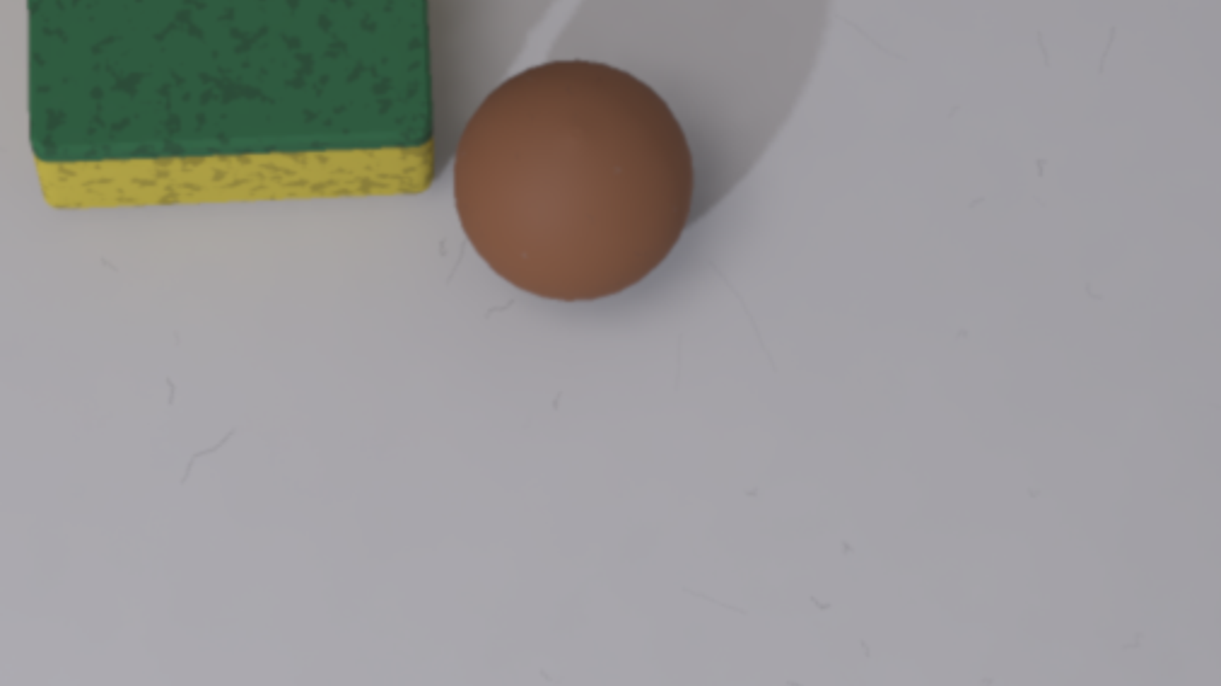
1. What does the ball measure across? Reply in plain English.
I'd put it at 1.5 in.
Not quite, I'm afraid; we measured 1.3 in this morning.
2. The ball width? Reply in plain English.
1.3 in wide.
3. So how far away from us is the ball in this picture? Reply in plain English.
Depth: 22.8 in.
